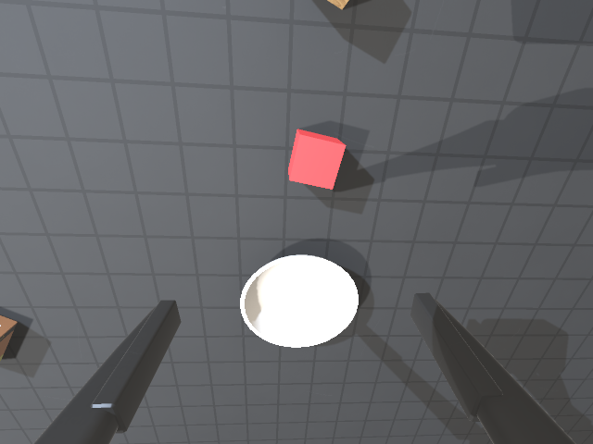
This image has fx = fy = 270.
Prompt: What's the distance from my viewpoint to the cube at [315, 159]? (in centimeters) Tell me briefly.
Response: 14.7 cm from the camera.

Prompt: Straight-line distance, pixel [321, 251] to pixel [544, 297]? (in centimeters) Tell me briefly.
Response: Around 20.2 cm.

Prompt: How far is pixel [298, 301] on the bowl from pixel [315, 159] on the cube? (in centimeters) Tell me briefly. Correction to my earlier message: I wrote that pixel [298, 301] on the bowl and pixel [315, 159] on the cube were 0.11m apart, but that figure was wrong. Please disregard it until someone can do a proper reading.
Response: About 12 cm.

